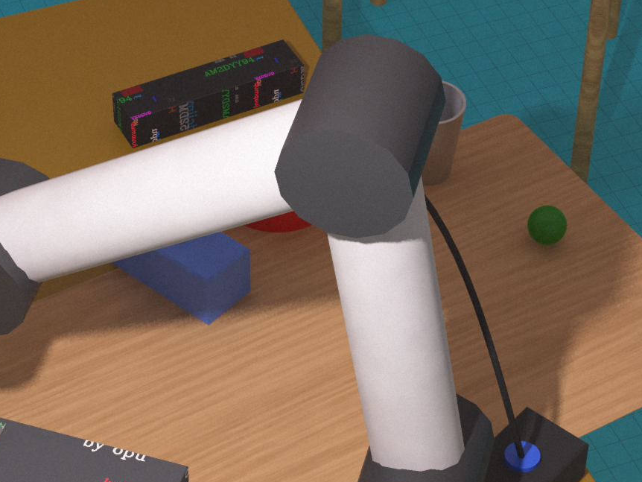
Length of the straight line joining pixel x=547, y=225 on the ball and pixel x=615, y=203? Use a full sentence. The direct distance between pixel x=547, y=225 on the ball and pixel x=615, y=203 works out to 1.22 metres.
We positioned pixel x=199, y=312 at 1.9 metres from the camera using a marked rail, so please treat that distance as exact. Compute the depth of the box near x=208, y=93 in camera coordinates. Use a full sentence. The camera sees the box near x=208, y=93 at a depth of 2.08 metres.
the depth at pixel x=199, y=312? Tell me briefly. The z-distance from the camera to pixel x=199, y=312 is 1.9 metres.
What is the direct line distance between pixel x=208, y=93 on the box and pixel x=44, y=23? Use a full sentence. Going straight from pixel x=208, y=93 on the box to pixel x=44, y=23 covers 0.24 metres.
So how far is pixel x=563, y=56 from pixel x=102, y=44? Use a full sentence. A string stretched from pixel x=563, y=56 to pixel x=102, y=44 would measure 1.33 metres.
